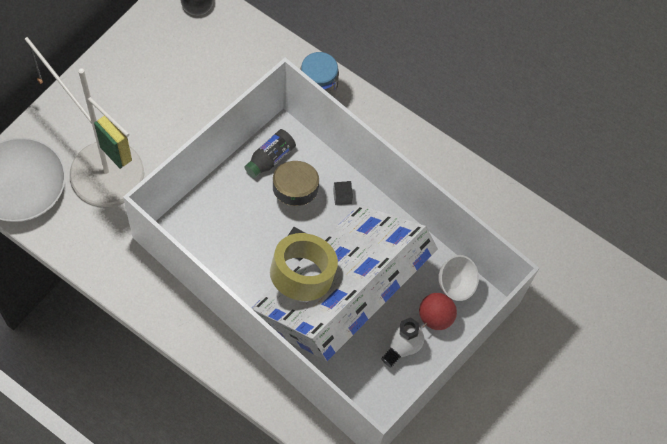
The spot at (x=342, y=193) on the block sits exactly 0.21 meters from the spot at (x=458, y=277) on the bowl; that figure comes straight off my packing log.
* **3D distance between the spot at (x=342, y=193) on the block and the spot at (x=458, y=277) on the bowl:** 0.21 meters.
